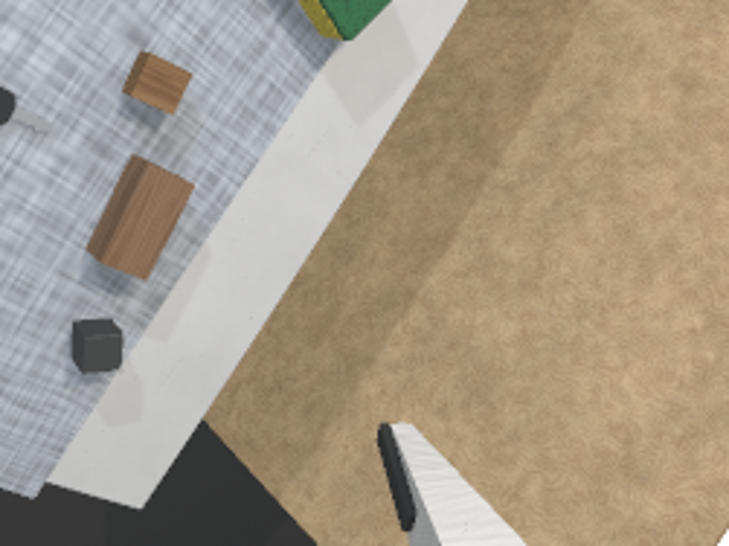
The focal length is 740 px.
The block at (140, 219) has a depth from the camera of 0.41 metres.
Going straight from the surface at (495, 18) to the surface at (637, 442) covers 0.57 metres.
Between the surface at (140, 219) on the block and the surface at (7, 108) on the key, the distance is 0.1 metres.
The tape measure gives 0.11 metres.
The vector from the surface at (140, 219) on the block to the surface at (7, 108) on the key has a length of 0.11 metres.
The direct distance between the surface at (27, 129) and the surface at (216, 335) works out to 0.22 metres.
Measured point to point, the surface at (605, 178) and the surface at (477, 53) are 0.3 metres apart.
